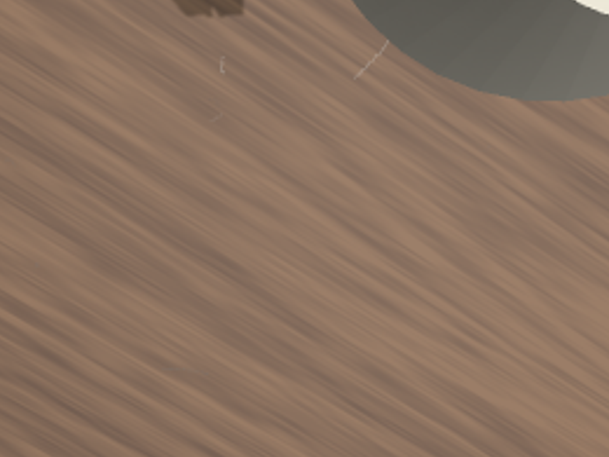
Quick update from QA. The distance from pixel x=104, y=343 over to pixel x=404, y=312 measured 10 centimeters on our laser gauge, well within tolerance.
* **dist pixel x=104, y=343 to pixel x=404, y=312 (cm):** 10
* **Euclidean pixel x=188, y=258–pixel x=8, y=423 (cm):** 9
